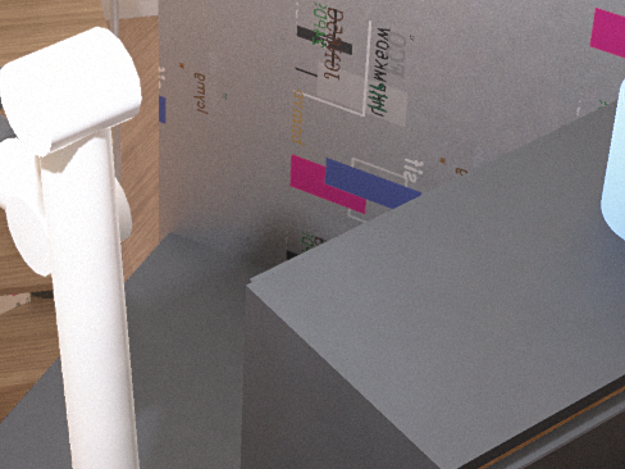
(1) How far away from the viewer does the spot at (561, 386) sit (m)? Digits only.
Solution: 1.27
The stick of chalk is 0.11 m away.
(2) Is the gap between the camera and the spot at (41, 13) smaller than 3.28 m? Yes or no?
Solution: Yes
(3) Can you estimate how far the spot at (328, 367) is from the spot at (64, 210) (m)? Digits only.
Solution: 0.26
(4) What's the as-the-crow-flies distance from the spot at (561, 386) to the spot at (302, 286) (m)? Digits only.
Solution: 0.16
